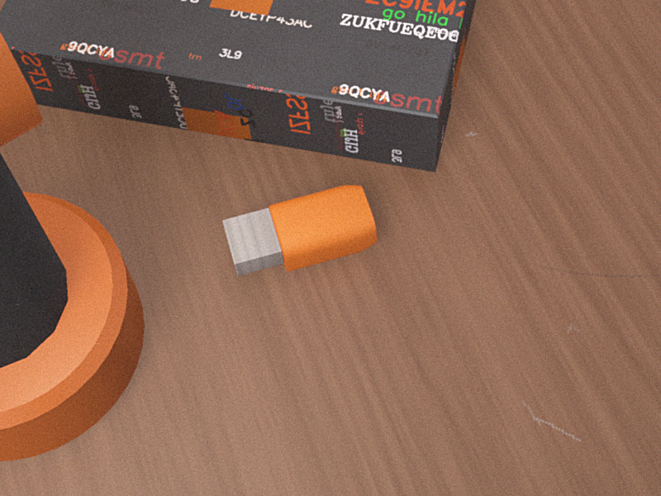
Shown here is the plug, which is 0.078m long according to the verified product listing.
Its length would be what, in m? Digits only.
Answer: 0.078
